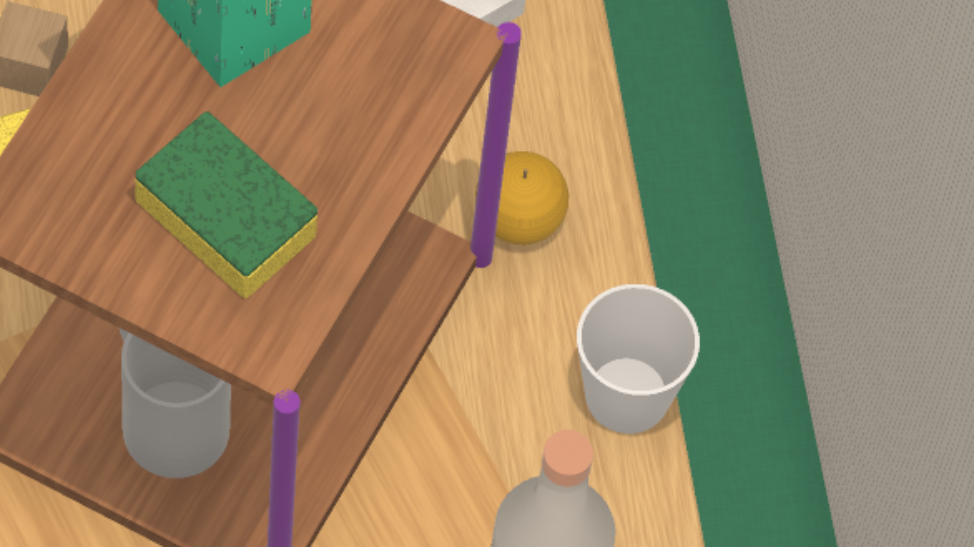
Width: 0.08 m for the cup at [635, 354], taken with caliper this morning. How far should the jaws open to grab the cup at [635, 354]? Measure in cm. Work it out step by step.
True size ≈ 8.0 cm (from the question)
There's nothing to calculate: the width is 8.0 cm.
